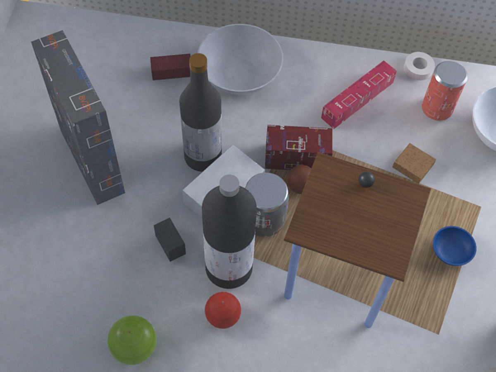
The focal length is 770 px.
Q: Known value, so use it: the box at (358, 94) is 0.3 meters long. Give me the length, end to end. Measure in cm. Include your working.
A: Physical size = 30.0 cm, as given
So the length is 30.0 cm.
